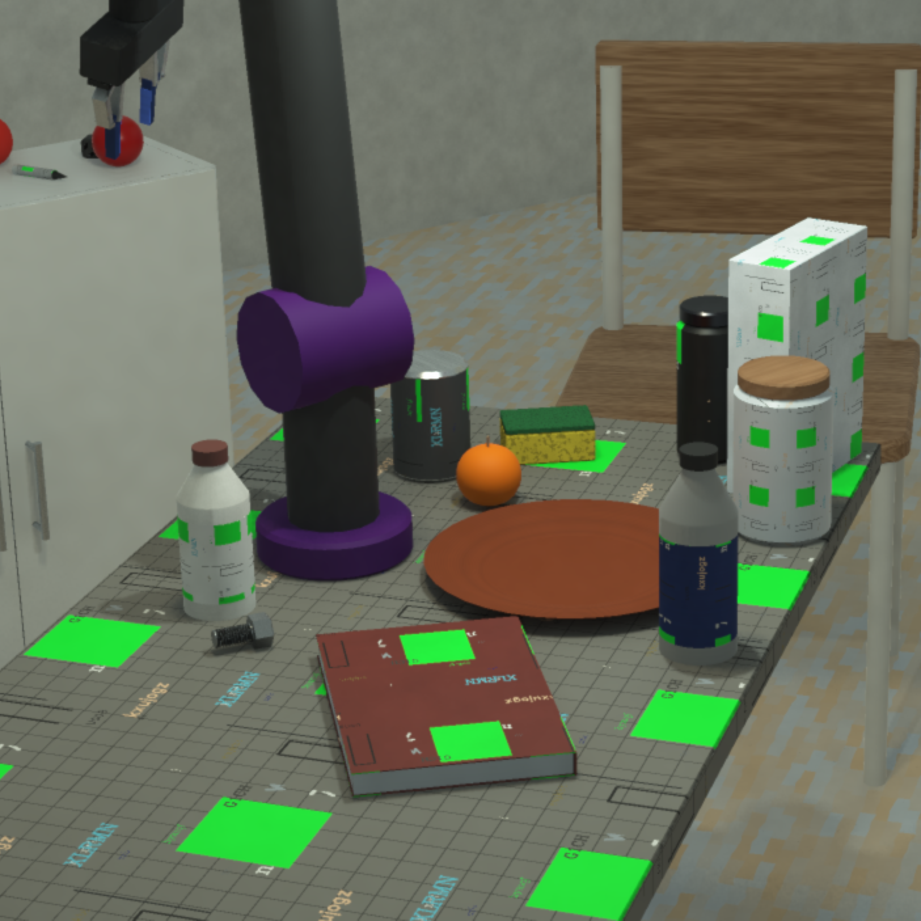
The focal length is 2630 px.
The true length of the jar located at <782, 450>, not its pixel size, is 0.17 m.
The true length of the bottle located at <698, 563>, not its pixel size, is 0.18 m.
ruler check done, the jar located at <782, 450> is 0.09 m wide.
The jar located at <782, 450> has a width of 0.09 m.
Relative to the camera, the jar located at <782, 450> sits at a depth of 2.44 m.
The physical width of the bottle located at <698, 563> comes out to 0.07 m.
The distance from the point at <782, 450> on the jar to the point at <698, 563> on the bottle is 0.27 m.
